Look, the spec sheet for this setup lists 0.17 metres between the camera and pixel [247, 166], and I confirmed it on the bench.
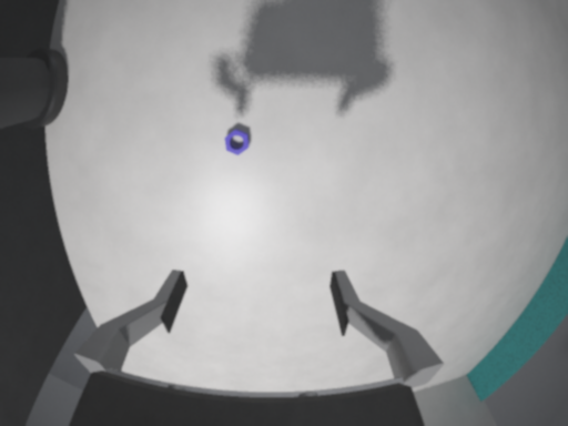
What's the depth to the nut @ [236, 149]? ~0.16 metres
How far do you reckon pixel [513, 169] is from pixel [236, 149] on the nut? ~0.28 metres
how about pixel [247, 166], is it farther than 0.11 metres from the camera yes
